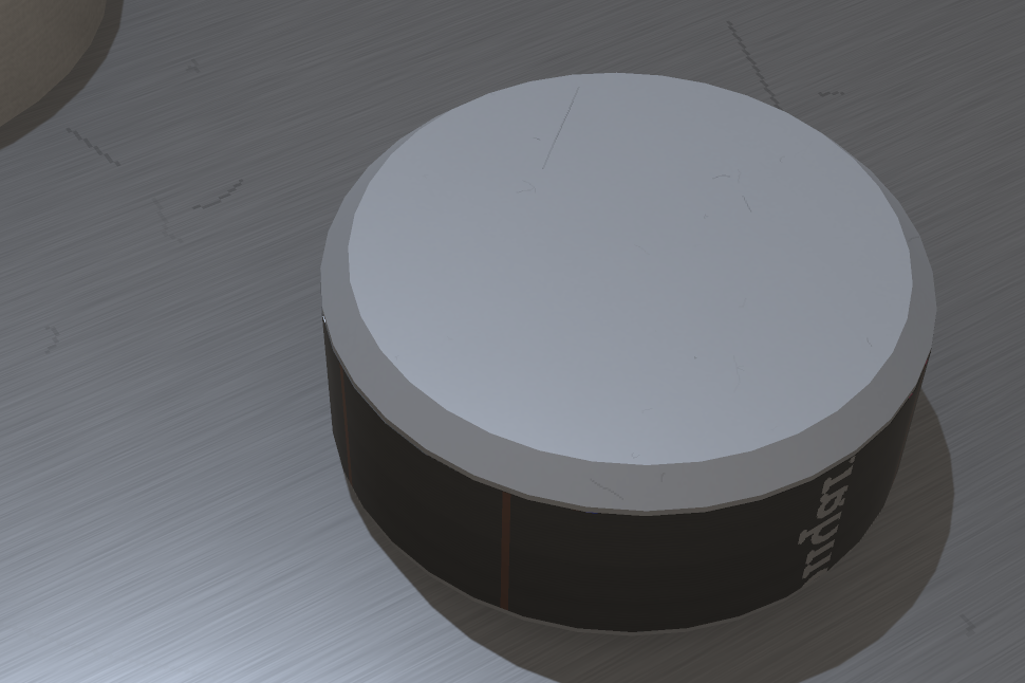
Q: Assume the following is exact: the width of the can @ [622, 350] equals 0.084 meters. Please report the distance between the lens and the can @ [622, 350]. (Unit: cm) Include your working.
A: Real size ≈ 8.4 cm (as stated)
Edge pixels: (325, 354), (930, 354)
Size in pixels = 930 - 325 = 605 px
Focal length ≈ 1800 px
Depth = focal length × real size / size in pixels = 1800 × 8.4 / 605 = 25.0 cm
